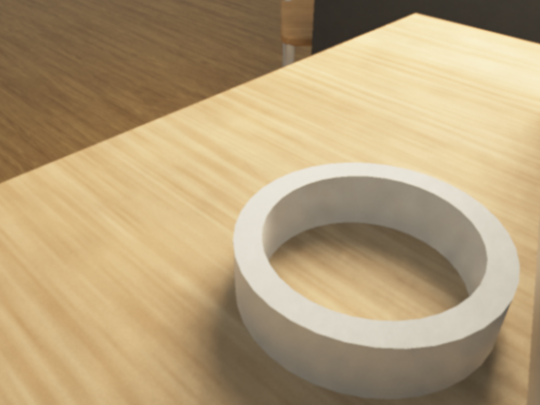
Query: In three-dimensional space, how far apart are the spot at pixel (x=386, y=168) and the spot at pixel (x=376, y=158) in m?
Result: ~0.053 meters
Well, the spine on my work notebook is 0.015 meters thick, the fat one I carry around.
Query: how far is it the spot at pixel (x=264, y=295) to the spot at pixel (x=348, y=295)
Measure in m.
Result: ~0.046 meters
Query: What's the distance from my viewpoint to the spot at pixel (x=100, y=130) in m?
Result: ~2.151 meters
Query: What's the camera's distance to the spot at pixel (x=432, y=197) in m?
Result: ~0.208 meters
